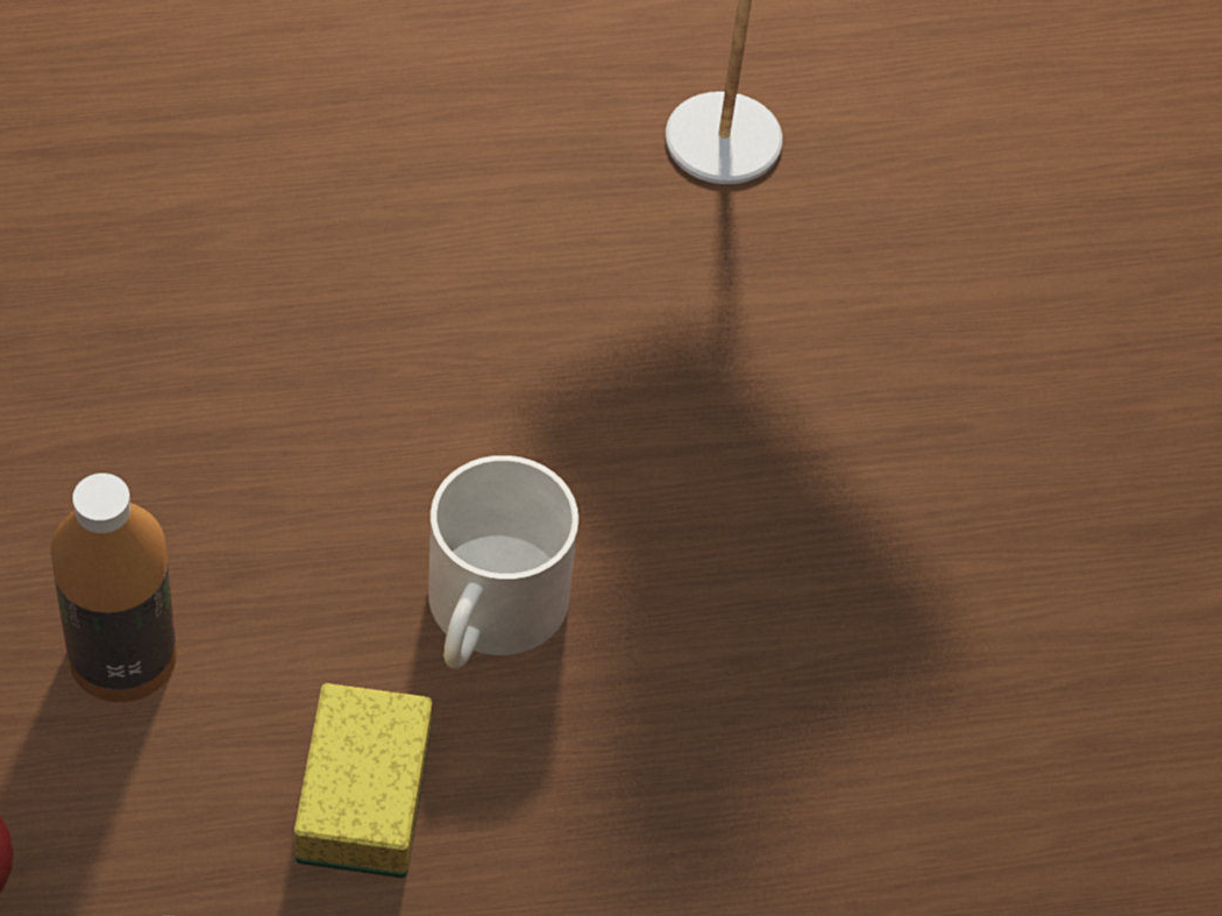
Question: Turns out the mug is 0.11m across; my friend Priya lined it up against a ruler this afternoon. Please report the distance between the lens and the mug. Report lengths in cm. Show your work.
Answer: Physical span ≈ 11.0 cm (your figure)
Edge pixels: (429, 560), (572, 565)
Span in the image = √((572 - 429)² + (565 - 560)²) = 143 px
Focal length ≈ 2890 px
Distance = focal length · physical span / span in the image = 2890 · 11.0 / 143 = 222.3 cm
